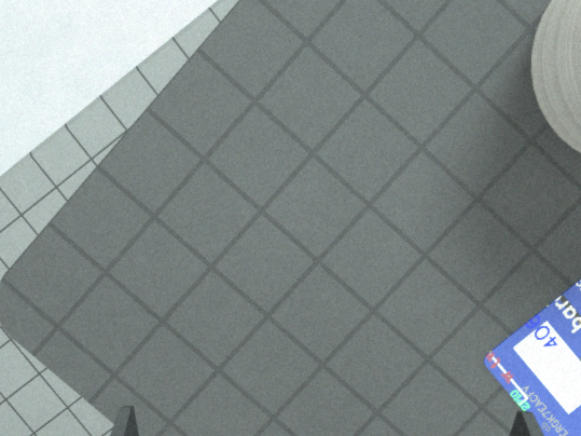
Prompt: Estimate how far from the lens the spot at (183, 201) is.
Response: about 8.4 in

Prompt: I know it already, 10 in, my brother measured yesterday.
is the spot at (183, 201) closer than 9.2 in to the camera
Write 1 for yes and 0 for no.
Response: 0

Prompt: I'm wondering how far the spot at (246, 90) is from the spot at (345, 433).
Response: about 5.7 in

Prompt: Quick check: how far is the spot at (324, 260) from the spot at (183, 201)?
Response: about 2.4 in

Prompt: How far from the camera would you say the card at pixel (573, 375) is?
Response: about 10.3 in

